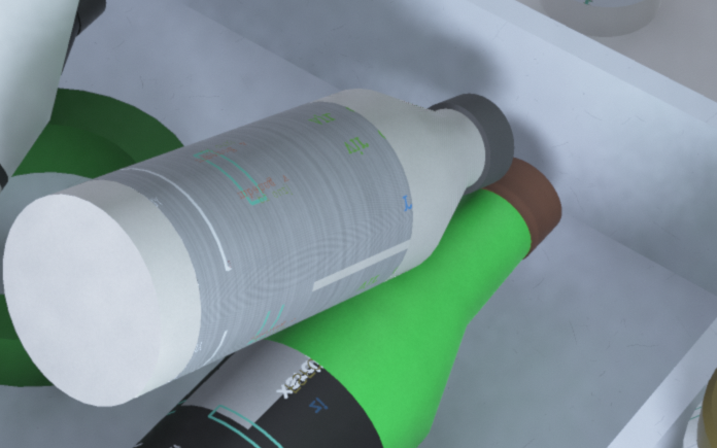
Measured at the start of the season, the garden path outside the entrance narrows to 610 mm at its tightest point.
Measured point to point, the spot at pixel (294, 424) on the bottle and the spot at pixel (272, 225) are 68 mm apart.
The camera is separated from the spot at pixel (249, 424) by 636 mm.
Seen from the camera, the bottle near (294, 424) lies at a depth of 639 mm.
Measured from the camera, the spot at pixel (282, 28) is 810 mm away.
